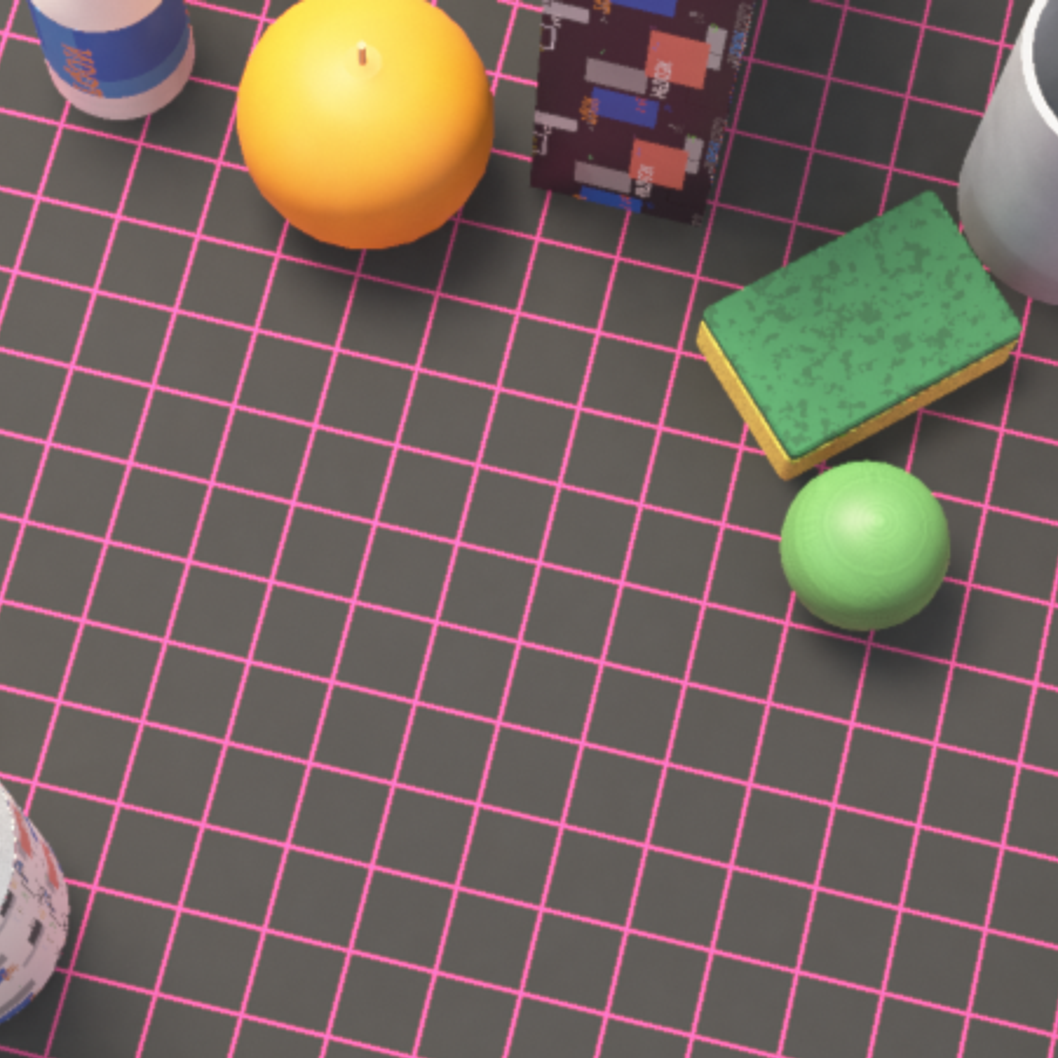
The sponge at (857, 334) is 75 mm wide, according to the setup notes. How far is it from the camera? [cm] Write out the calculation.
Actual size ≈ 7.5 cm (your figure)
Edges: (814, 252), (904, 416)
Size in pixels = √((904 − 814)² + (416 − 252)²) = 187 px
Focal length ≈ 2620 px
Distance from the camera = focal length × actual size / size in pixels = 2620 × 7.5 / 187 = 105.1 cm
